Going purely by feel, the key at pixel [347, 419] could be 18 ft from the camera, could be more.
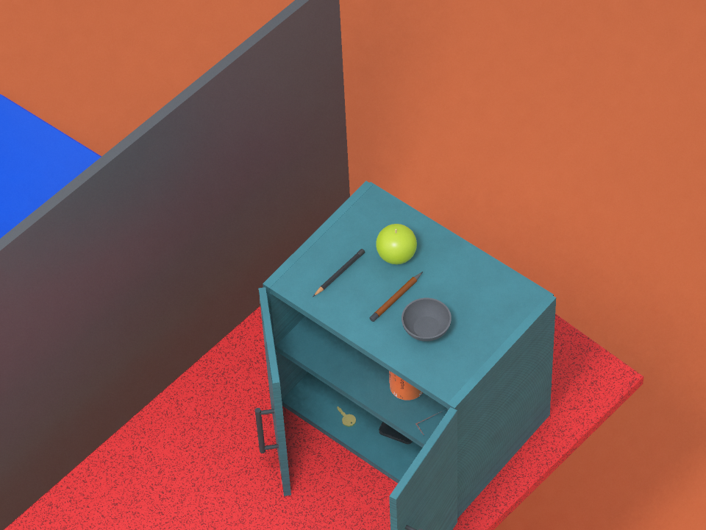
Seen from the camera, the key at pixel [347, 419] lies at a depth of 16 ft.
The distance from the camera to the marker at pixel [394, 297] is 15 ft.
